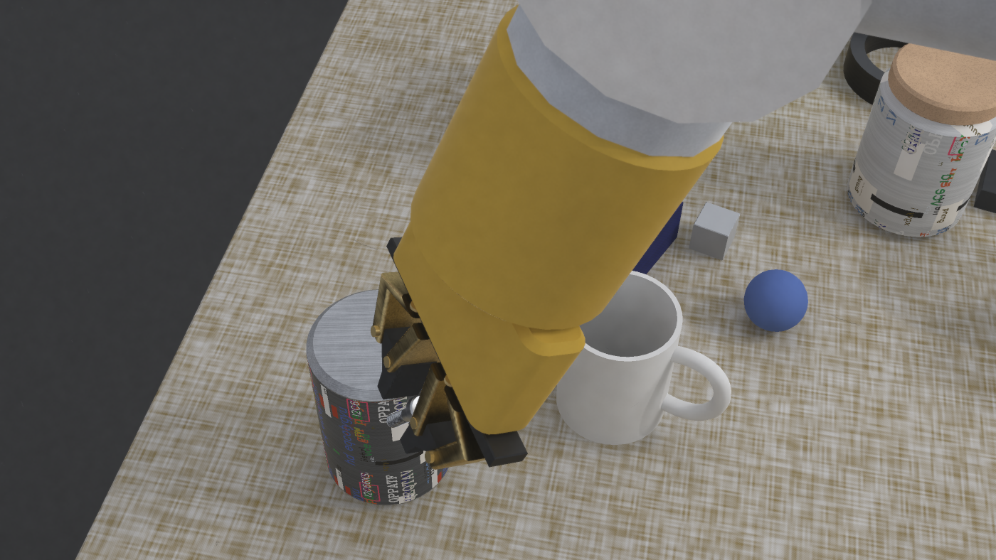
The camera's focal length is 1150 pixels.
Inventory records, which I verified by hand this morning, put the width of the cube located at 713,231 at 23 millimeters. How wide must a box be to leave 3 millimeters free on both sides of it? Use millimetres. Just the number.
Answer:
29
